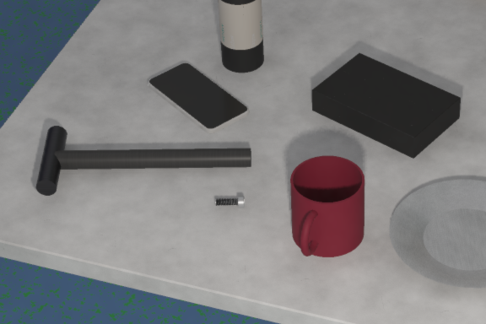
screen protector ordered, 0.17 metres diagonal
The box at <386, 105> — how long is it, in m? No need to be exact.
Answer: The span of the box at <386, 105> along its longest direction is 0.2 metres.
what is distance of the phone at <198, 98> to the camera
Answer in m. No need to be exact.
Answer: Relative to the camera, the phone at <198, 98> sits at a depth of 2 metres.
